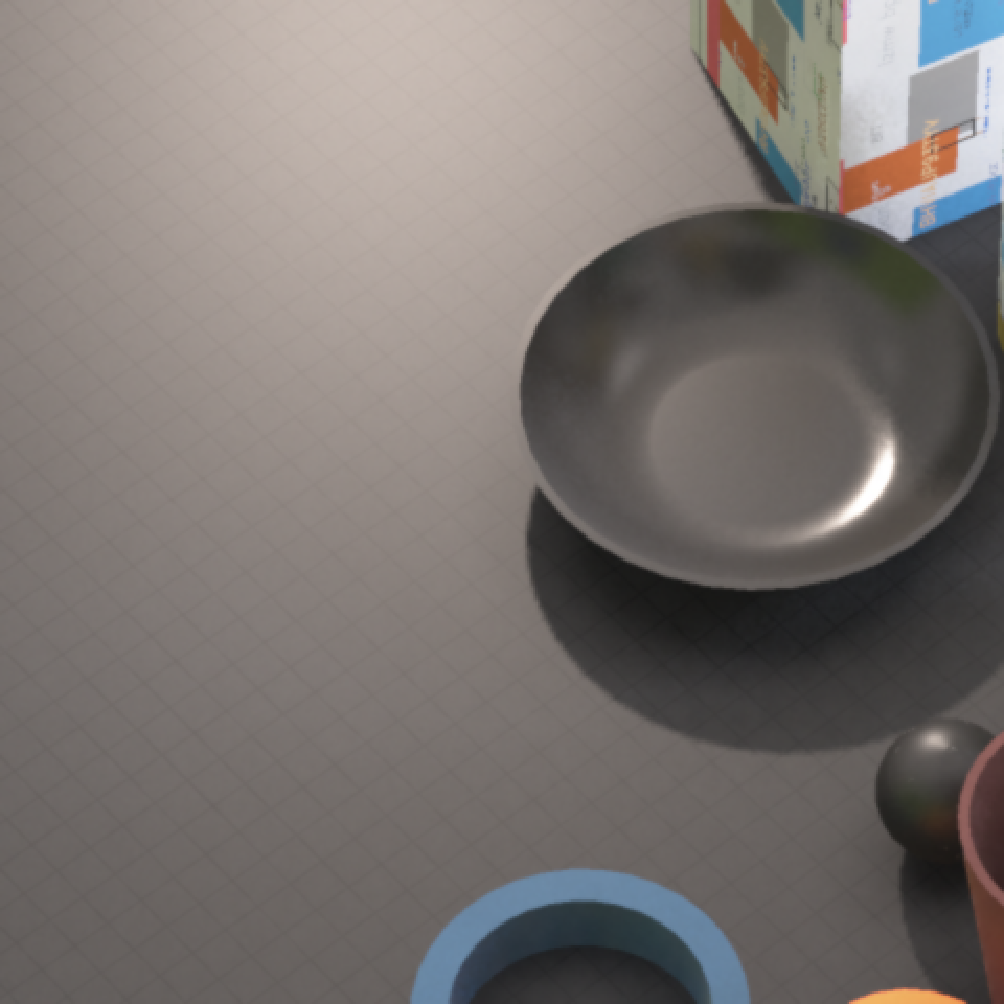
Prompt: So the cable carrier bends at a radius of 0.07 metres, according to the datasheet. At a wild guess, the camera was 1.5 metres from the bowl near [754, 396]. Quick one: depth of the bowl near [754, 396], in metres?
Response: 2

